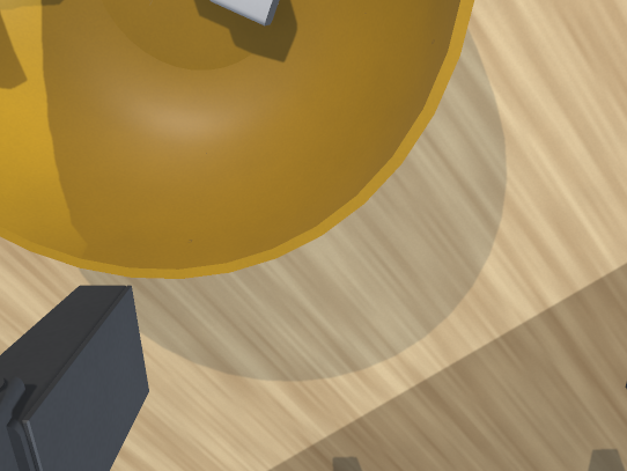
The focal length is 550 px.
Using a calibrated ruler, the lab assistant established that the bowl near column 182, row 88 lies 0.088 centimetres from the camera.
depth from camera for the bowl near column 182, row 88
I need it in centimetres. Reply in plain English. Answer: That 0.088 centimetres doesn't fit this picture. I'd estimate 19 centimetres.
